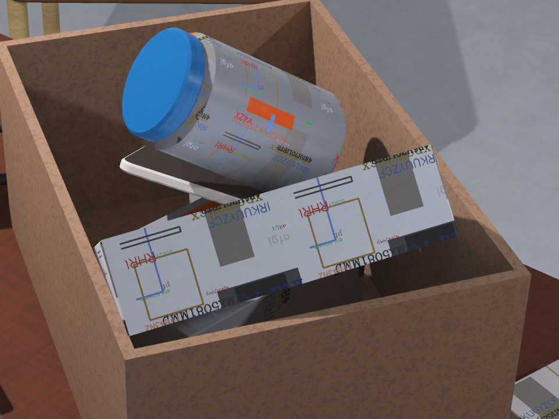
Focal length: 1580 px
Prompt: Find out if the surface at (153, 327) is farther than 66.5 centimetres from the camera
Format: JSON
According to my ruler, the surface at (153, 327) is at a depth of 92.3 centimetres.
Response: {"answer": true}

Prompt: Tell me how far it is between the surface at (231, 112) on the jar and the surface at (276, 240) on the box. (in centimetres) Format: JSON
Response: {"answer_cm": 15.8}

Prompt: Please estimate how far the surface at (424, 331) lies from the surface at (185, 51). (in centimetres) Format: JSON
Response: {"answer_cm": 25.3}

